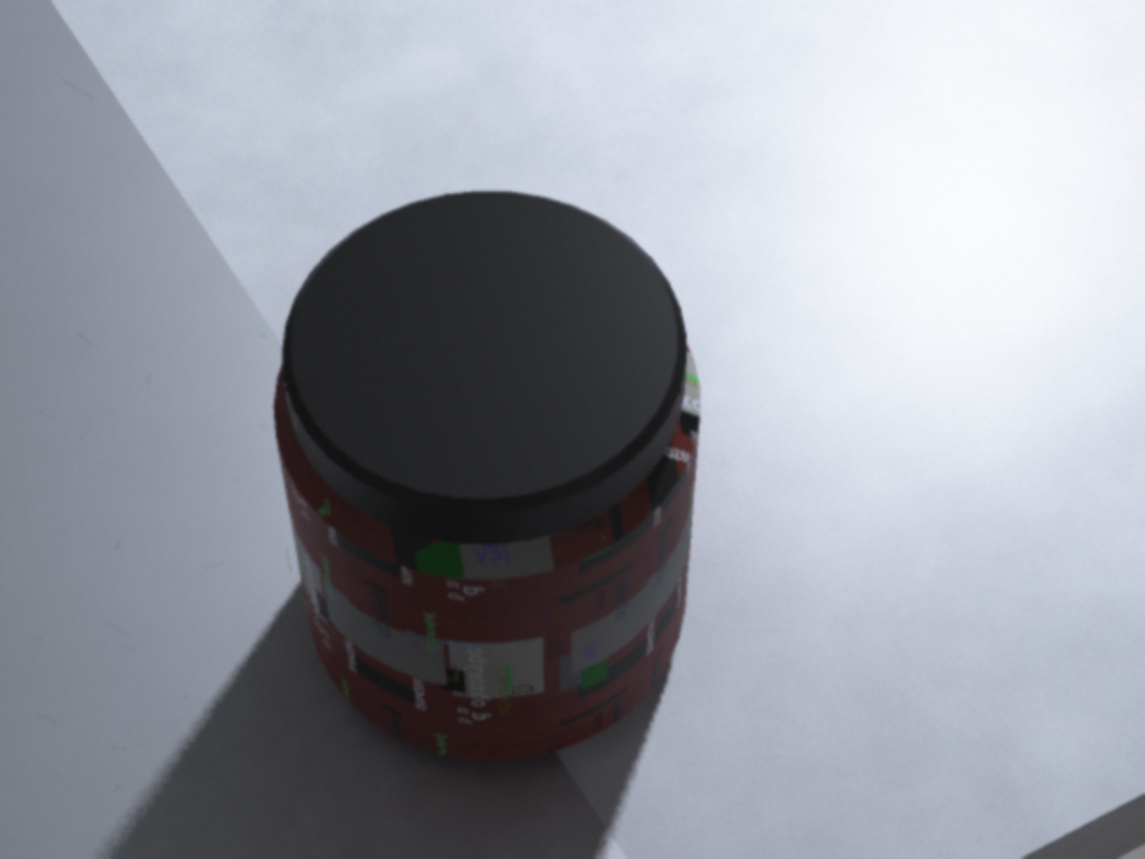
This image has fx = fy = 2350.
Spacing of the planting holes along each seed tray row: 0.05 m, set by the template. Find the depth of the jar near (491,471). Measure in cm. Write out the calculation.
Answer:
Physical size ≈ 8.3 cm
Edge pixels: (283, 475), (695, 475)
Size in pixels = 695 - 283 = 412 px
Distance from the camera = focal length × physical size / size in pixels = 2350 × 8.3 / 412 = 47.3 cm
